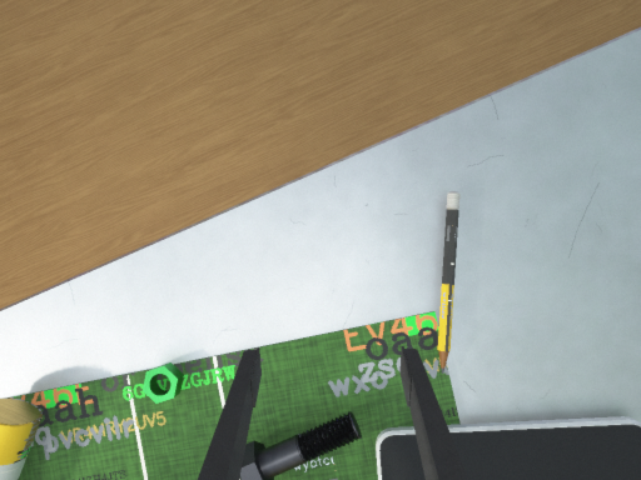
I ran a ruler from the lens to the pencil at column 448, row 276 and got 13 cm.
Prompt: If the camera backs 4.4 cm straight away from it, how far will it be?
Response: 17.4 cm

